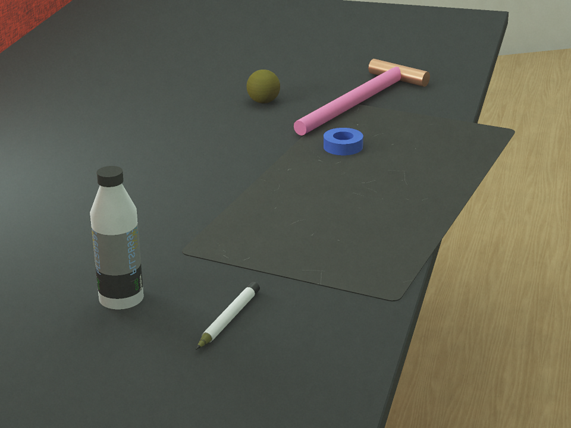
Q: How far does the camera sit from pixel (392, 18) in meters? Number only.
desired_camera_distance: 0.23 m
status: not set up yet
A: 2.37
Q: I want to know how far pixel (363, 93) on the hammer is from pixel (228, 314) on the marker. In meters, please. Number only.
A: 0.69
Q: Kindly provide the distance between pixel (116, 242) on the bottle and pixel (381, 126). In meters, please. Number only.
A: 0.65
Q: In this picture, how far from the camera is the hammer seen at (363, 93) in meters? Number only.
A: 1.97
